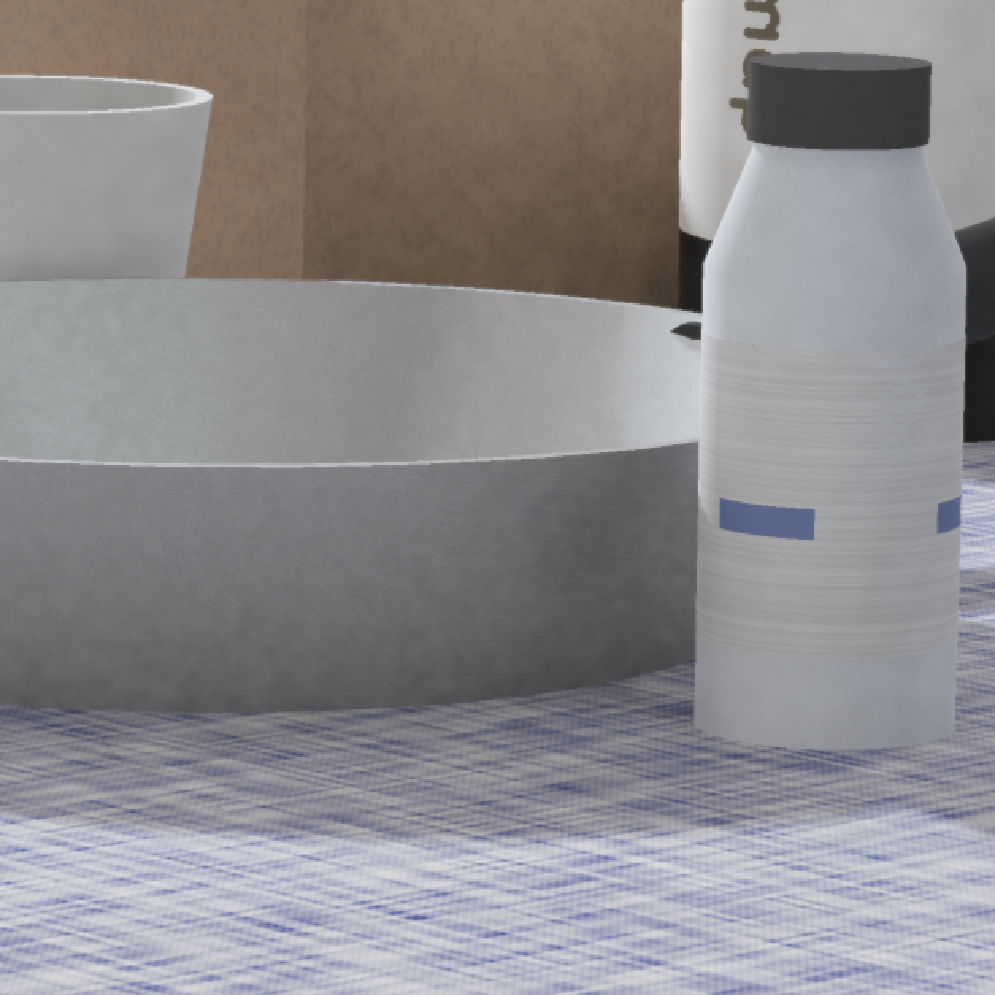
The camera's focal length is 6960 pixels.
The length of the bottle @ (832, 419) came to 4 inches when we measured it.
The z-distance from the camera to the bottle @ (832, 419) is 40 inches.
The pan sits 40 inches from the camera.
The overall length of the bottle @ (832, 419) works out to 4 inches.
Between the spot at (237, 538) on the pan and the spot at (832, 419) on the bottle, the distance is 4 inches.
